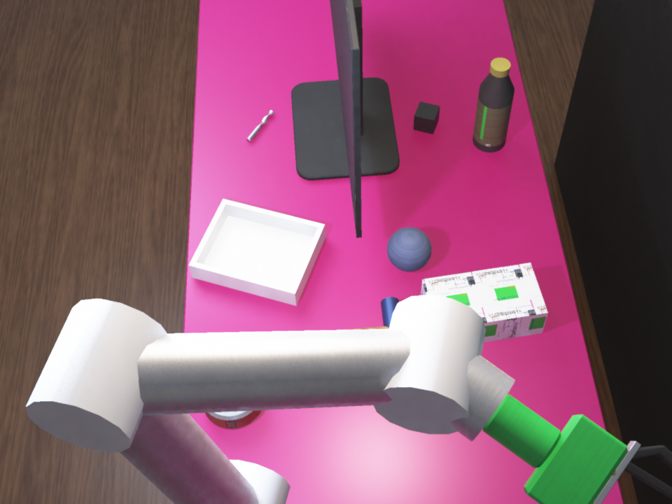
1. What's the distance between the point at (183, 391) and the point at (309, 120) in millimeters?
884 millimetres.
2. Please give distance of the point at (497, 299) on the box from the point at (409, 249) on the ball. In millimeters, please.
147 millimetres.
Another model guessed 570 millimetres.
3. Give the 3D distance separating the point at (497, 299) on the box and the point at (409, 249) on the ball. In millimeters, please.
147 millimetres.
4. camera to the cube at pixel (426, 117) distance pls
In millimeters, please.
1538 millimetres.
